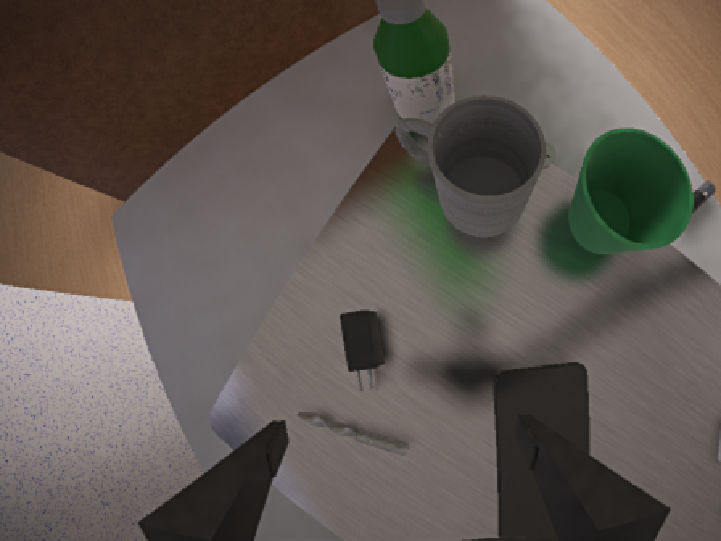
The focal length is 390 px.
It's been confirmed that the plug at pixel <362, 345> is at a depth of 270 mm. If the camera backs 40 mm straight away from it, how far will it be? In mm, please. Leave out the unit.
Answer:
310
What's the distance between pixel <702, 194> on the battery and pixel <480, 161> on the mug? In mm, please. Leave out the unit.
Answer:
200
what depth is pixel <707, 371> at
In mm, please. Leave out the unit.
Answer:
221
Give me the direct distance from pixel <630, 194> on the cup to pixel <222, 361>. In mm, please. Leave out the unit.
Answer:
378
